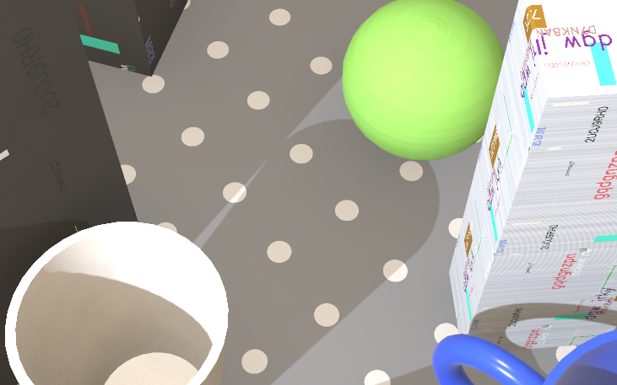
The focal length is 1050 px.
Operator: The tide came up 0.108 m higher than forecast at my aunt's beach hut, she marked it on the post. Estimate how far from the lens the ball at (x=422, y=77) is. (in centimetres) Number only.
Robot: 39.1
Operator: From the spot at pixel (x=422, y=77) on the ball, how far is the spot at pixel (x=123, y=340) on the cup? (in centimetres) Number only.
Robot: 14.7
